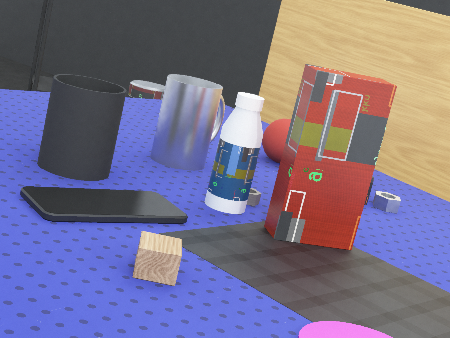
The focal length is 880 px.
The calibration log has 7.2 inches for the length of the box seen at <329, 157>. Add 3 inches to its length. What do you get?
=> 10.2 inches.
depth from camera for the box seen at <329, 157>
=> 35.1 inches.
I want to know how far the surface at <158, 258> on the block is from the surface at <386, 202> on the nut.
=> 18.8 inches.
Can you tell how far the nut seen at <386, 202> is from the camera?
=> 43.7 inches.
